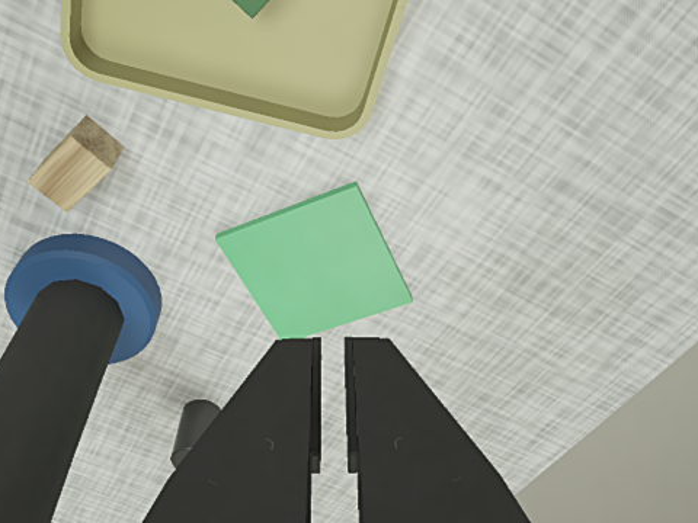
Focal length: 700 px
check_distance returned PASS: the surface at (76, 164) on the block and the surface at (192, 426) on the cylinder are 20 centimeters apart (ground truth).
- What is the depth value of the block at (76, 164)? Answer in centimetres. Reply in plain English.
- The depth of the block at (76, 164) is 35 centimeters.
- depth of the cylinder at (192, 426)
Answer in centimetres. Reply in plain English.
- The camera depth at the cylinder at (192, 426) is 47 centimeters.
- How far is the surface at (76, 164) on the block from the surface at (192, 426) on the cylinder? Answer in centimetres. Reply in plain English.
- The Euclidean distance from the surface at (76, 164) on the block to the surface at (192, 426) on the cylinder measures 20 centimeters.
